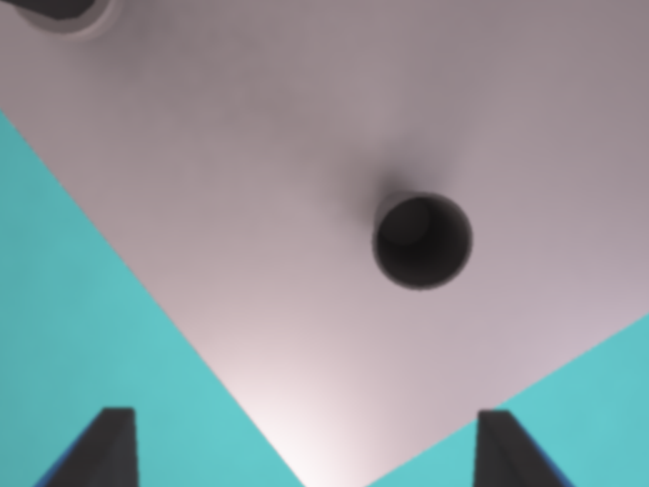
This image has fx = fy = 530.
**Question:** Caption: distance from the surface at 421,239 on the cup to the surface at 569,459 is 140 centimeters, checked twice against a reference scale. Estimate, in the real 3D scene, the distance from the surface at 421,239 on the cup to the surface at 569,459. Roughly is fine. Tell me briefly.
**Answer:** According to the information above, 140 centimeters.

